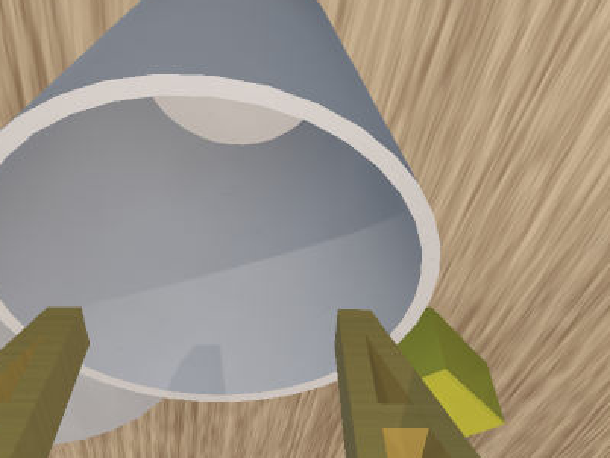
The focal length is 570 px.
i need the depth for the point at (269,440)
about 30.9 centimetres

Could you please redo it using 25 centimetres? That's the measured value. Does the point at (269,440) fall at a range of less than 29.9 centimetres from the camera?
yes

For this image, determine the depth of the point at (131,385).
about 9.7 centimetres

